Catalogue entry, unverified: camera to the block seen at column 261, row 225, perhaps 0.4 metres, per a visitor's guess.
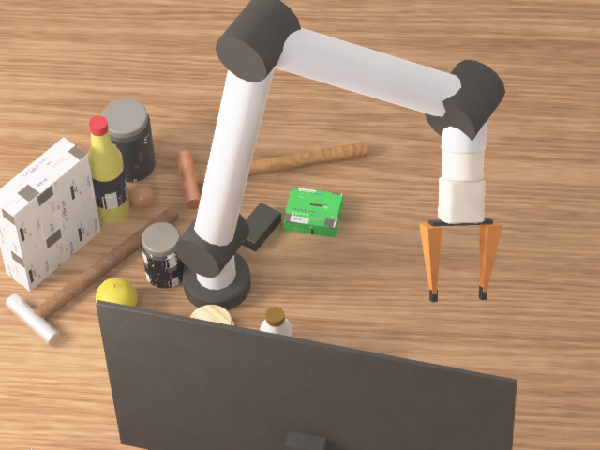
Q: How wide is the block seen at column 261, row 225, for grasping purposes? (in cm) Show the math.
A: Depth ≈ 387.3 cm
Edges: (248, 217), (268, 234)
Size in the image = √((268 − 248)² + (234 − 217)²) = 26 px
Focal length ≈ 2310 px
Physical size = depth × size in the image ÷ focal length = 387.3 × 26 ÷ 2310 = 4.4 cm
